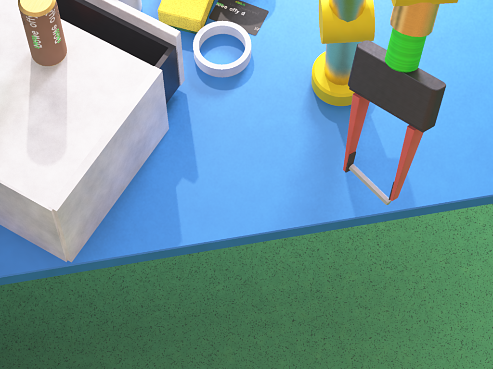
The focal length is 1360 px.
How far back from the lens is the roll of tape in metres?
2.22
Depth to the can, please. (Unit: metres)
1.92
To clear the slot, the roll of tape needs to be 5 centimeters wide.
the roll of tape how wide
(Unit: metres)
0.09
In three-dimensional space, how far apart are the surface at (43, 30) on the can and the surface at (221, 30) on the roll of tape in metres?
0.39
